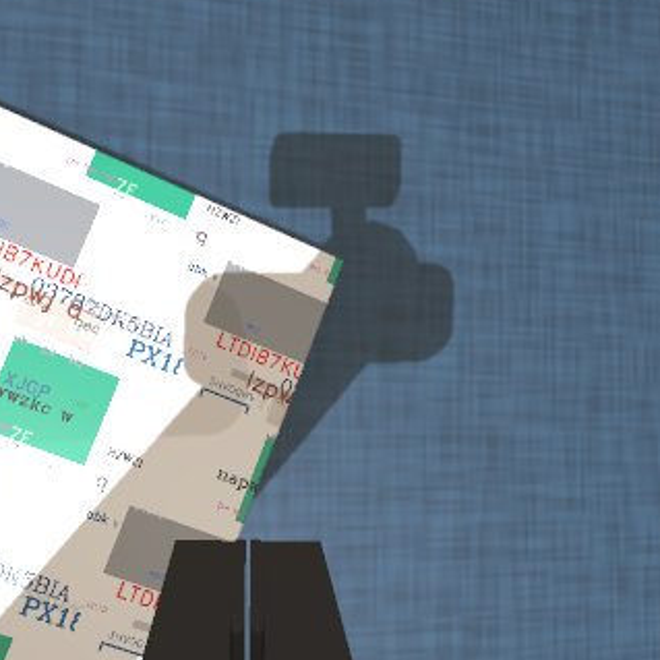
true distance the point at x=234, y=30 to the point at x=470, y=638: 296 millimeters
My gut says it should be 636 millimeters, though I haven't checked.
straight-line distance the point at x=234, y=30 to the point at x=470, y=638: 296 millimeters
